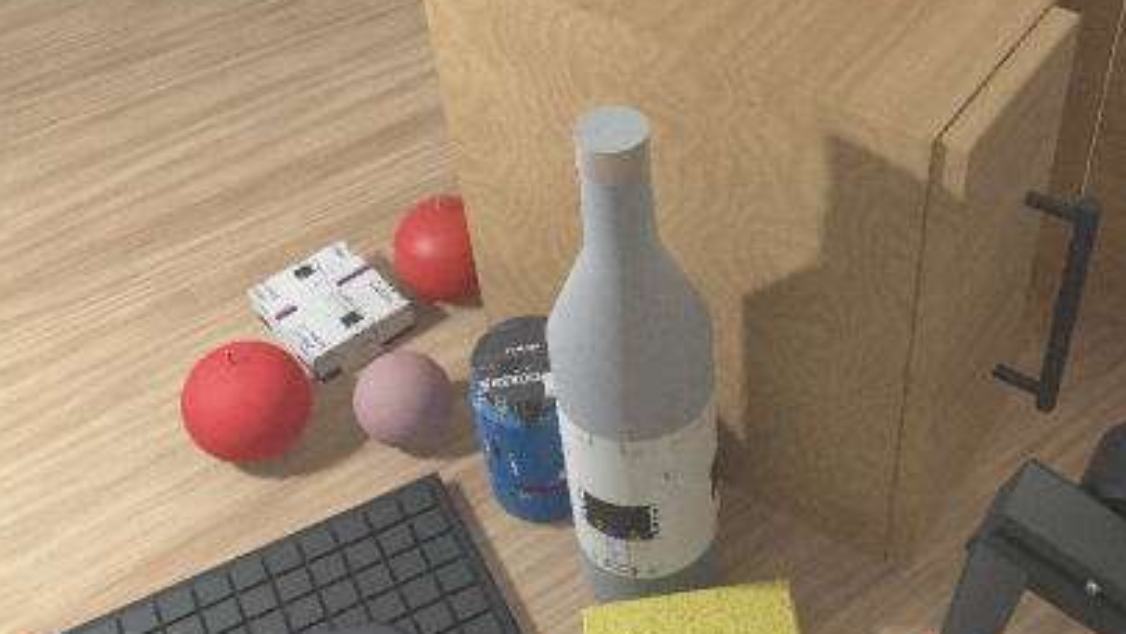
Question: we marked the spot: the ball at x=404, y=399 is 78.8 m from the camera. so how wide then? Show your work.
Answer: 78.8 m can't be right, so I'll go by the picture.
Distance ≈ 78.8 cm
Edge pixels: (354, 399), (451, 399)
Size in pixels = 451 - 354 = 97 px
Focal length ≈ 1380 px
Physical size = distance · size in pixels / focal length = 78.8 · 97 / 1380 = 5.5 cm
